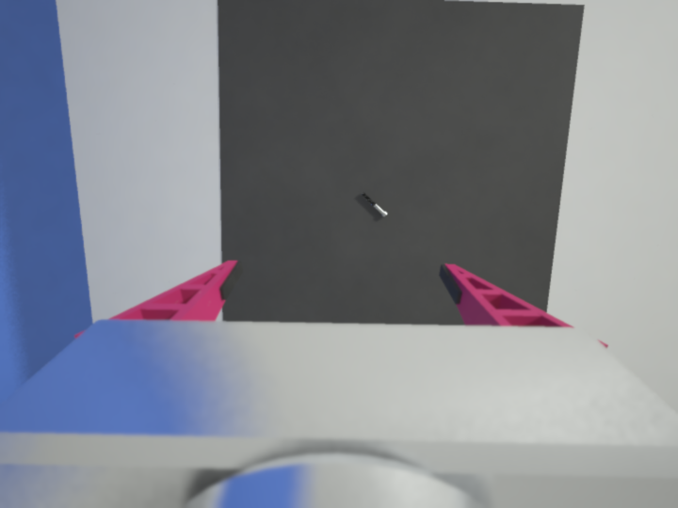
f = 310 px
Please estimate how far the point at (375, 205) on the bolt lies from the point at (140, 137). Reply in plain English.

About 8.9in.

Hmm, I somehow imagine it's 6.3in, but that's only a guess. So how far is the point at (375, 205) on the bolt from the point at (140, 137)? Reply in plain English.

Around 8.9in.

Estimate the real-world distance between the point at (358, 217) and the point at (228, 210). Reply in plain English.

It comes to 4.9in.

